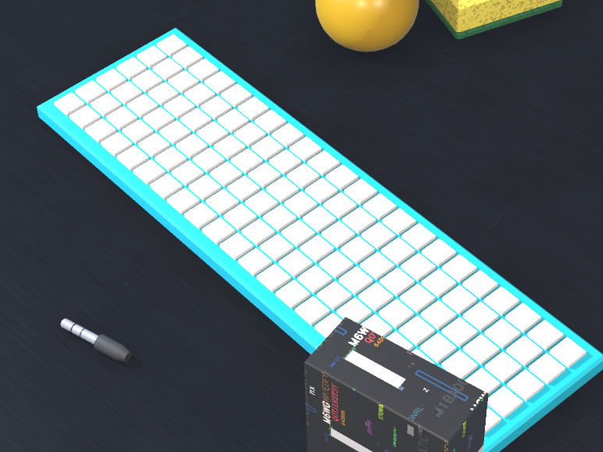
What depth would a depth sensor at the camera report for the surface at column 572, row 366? 1016 millimetres.
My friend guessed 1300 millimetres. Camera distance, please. 1016 millimetres.
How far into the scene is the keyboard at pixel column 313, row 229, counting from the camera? 1101 millimetres.
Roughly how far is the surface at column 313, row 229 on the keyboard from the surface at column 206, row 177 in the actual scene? 88 millimetres.
